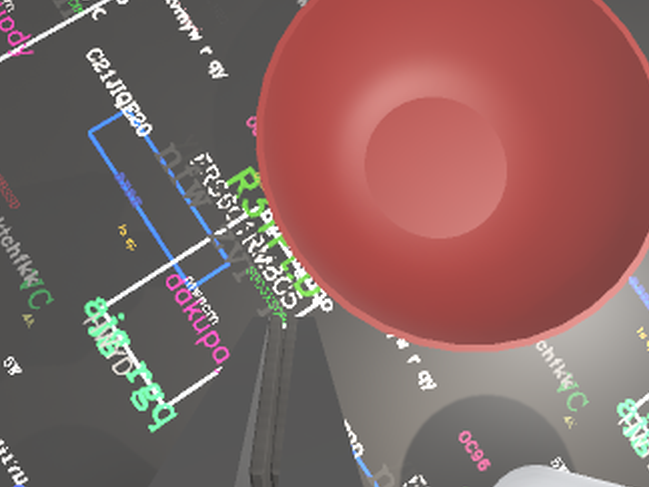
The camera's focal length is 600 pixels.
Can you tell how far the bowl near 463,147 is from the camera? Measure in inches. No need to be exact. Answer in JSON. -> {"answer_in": 12}
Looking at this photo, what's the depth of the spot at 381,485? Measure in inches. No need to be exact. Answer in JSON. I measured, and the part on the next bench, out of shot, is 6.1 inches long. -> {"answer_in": 12}
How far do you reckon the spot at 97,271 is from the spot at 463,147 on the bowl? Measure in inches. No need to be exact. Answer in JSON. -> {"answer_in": 8}
